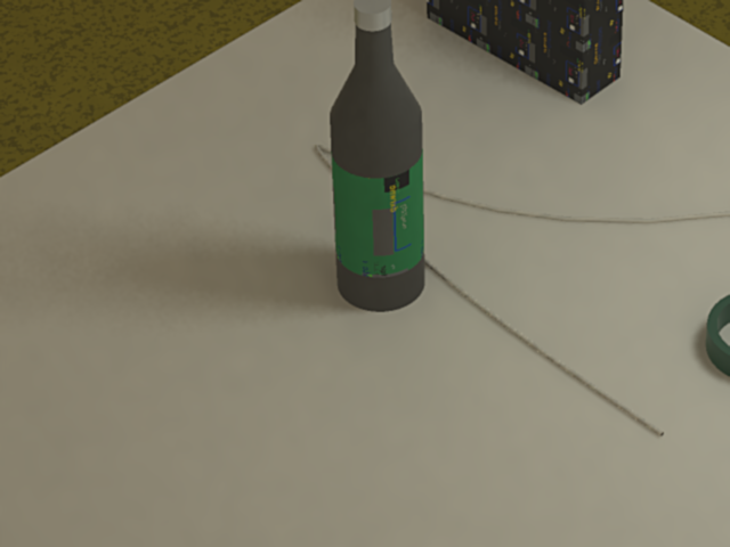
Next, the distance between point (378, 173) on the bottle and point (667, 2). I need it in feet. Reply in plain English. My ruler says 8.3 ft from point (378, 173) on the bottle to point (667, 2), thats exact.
It comes to 8.3 ft.
